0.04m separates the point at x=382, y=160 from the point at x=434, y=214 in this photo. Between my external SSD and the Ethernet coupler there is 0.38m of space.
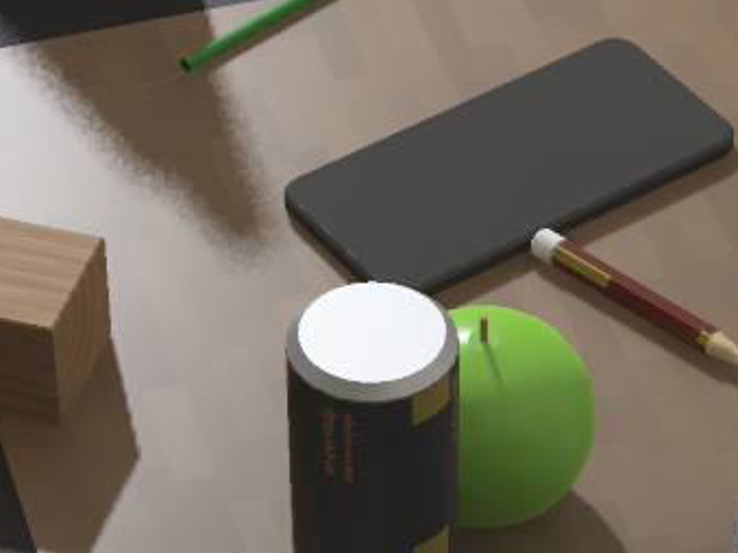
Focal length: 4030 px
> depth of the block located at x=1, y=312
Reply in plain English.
Seen from the camera, the block located at x=1, y=312 lies at a depth of 1.52m.
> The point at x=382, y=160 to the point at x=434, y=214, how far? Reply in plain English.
The segment joining the point at x=382, y=160 and the point at x=434, y=214 has a length of 0.04m.
